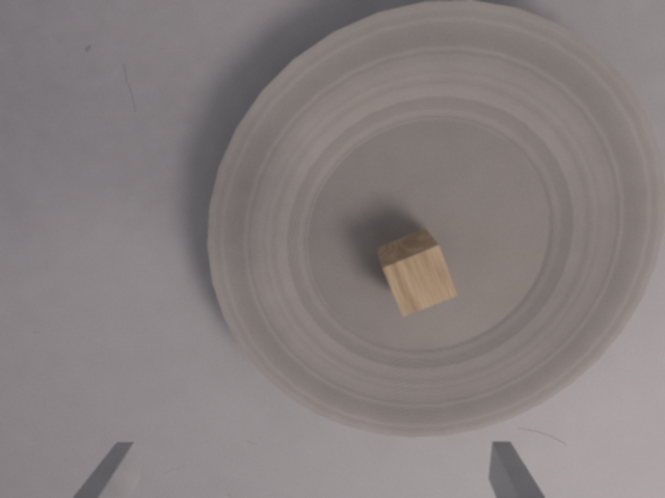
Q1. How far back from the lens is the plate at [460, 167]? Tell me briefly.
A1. Approximately 7.8in.

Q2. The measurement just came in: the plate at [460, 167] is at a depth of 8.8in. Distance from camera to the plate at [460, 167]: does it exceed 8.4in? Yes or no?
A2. yes

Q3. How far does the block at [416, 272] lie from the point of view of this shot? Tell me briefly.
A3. Depth: 8.3in.

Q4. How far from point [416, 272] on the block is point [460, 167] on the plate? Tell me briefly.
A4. It comes to 2.3in.

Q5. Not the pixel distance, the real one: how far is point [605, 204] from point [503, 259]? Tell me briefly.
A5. I get 2.2in.

